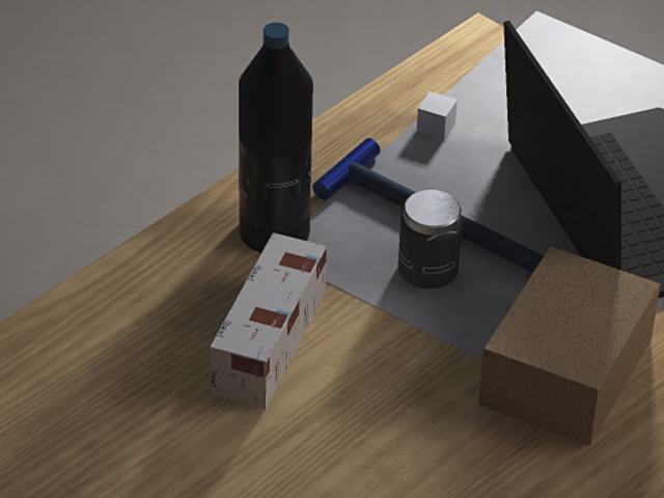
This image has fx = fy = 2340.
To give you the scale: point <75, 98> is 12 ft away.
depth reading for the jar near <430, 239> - 8 ft.
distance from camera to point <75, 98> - 12 ft.
